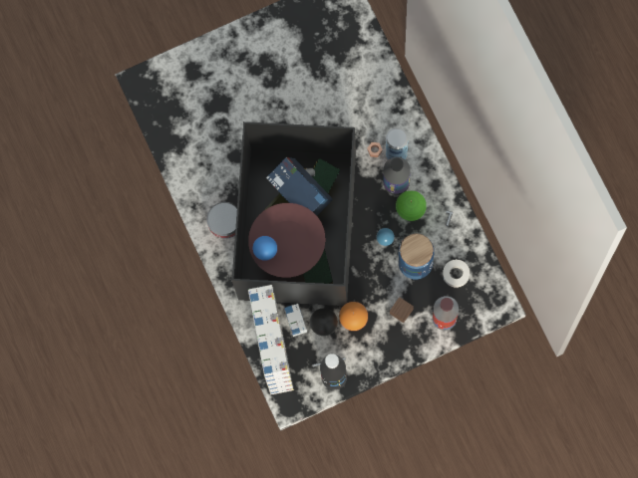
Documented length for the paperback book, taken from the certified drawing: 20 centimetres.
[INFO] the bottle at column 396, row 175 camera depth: 465 centimetres
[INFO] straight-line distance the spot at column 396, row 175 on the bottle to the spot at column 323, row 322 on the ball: 39 centimetres
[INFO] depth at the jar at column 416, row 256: 460 centimetres
